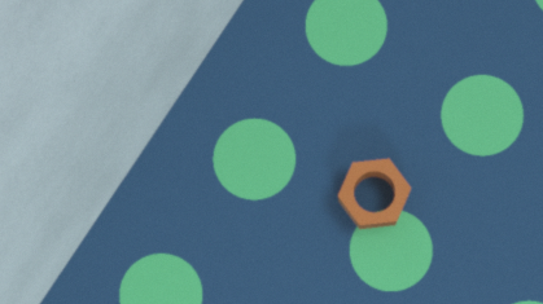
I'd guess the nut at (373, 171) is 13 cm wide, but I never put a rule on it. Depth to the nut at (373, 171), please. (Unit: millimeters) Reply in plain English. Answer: The camera sees the nut at (373, 171) at a depth of 297 millimeters.
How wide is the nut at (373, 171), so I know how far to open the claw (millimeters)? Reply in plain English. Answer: The physical width of the nut at (373, 171) comes out to 13 millimeters.
